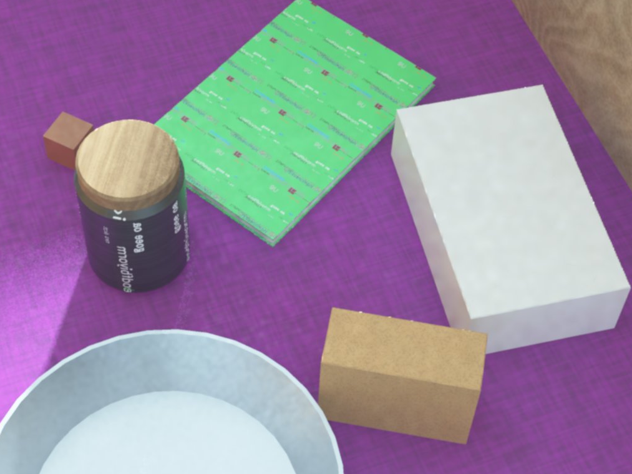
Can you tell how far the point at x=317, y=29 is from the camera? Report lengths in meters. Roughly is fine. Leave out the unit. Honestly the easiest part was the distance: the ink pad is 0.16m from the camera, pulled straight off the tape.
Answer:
1.19
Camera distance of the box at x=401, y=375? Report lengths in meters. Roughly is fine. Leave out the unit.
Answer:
0.92
